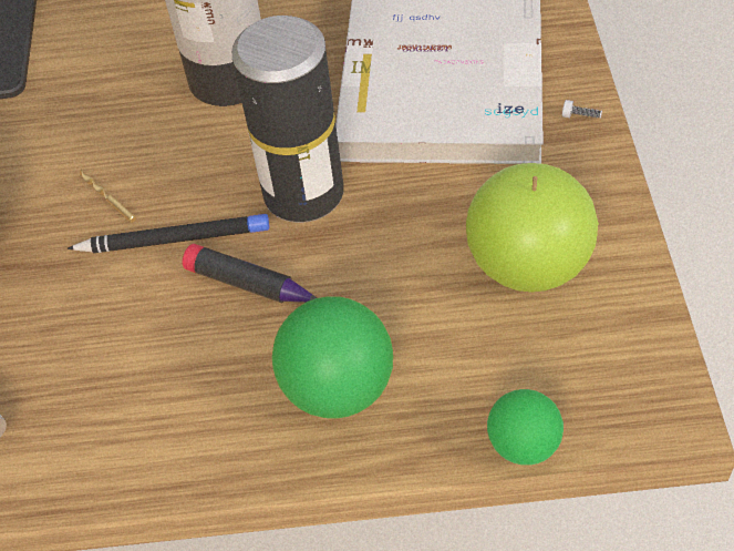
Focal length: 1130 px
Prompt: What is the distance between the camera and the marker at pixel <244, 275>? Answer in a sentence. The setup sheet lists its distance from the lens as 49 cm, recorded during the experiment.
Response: The marker at pixel <244, 275> has a depth from the camera of 49 cm.

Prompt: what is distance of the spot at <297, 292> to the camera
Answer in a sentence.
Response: The spot at <297, 292> has a depth from the camera of 48.6 cm.

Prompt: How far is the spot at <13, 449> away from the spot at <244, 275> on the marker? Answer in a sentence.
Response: In the real scene, the spot at <244, 275> on the marker and the spot at <13, 449> are separated by 12 cm, point to point.

